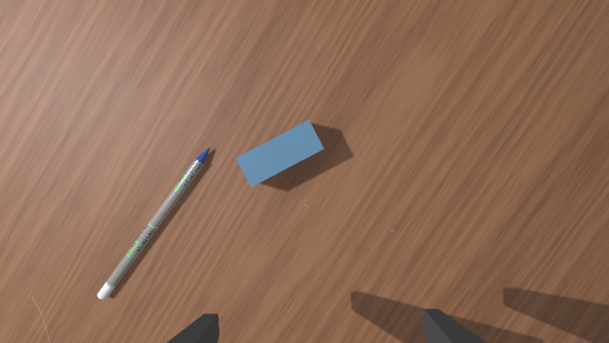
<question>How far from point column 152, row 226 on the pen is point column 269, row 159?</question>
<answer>About 3.9 inches</answer>
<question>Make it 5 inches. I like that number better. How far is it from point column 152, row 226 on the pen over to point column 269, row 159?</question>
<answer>About 3.9 inches</answer>
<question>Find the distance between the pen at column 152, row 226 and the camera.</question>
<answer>About 8.6 inches</answer>
